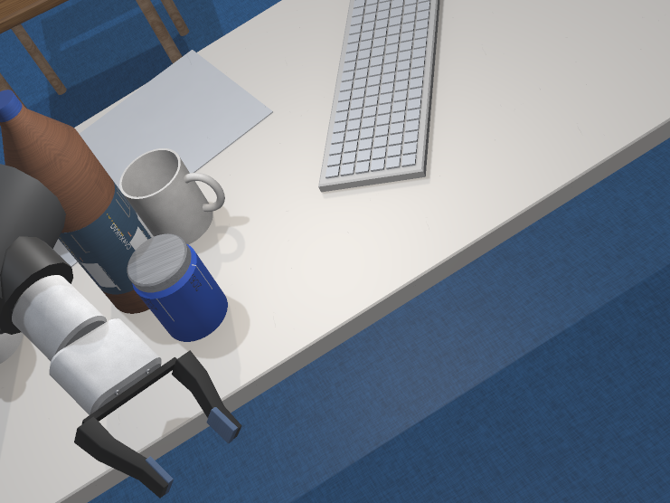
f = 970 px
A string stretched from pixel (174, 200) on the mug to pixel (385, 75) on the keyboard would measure 0.322 m.
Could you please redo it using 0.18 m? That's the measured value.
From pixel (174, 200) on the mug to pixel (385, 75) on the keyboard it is 0.18 m.
